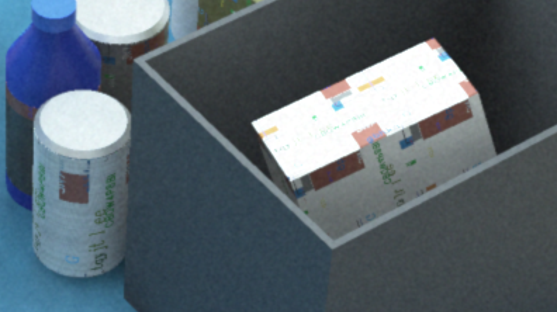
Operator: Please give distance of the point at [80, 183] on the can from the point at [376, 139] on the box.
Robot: 0.22 m.
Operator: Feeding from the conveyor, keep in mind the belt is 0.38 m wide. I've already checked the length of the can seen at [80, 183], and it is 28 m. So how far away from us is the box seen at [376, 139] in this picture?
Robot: 1.71 m.
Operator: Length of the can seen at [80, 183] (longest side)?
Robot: It looks closer to 0.13 m, so I'd double-check that 28 m.
